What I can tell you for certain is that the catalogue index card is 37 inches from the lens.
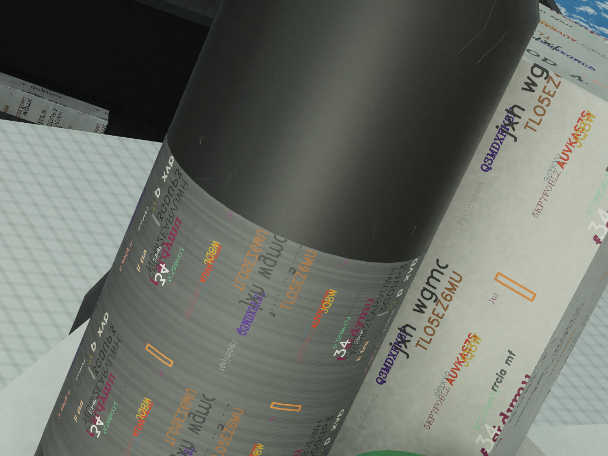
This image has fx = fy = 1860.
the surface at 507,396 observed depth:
25 inches
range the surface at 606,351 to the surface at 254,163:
46 inches
